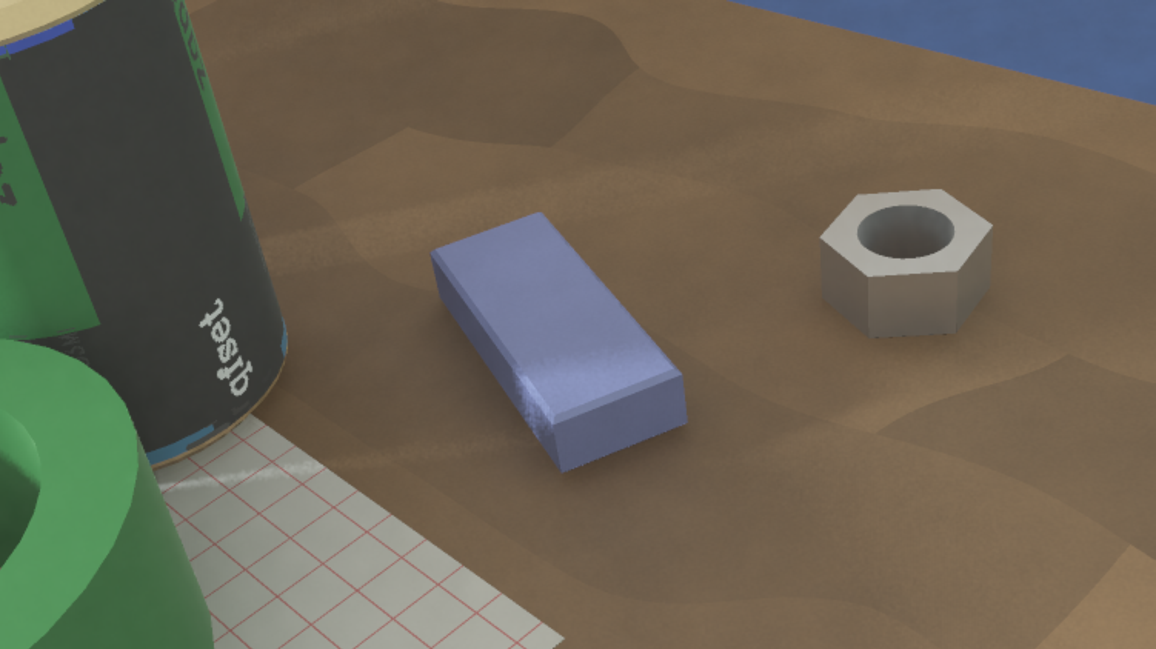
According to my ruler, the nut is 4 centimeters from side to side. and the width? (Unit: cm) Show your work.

True size = 4.0 cm, as given
Answer: 4.0 cm
